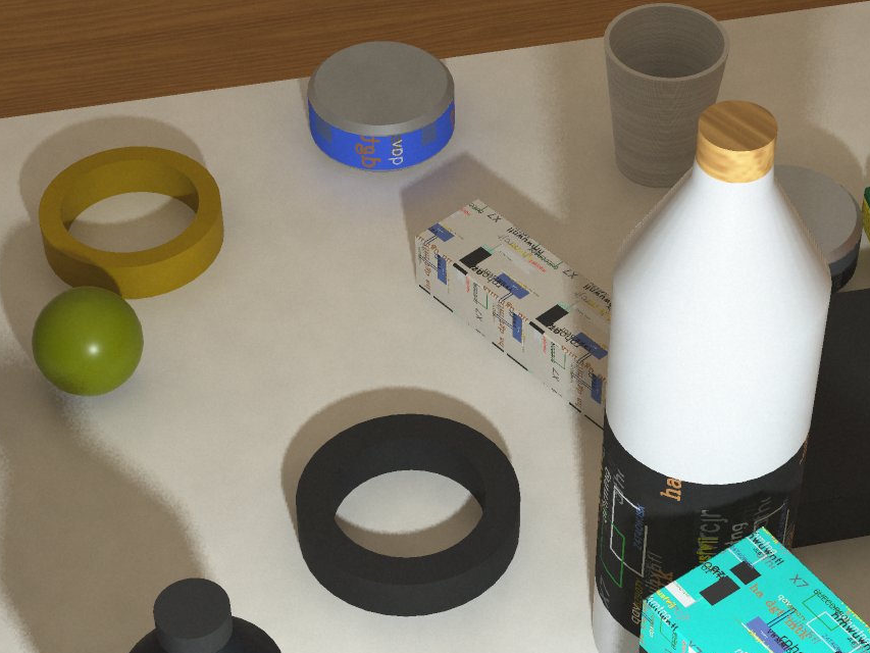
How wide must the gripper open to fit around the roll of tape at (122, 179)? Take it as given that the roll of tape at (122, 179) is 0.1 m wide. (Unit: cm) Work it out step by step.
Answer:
True size = 10.0 cm (given)
Answer: 10.0 cm
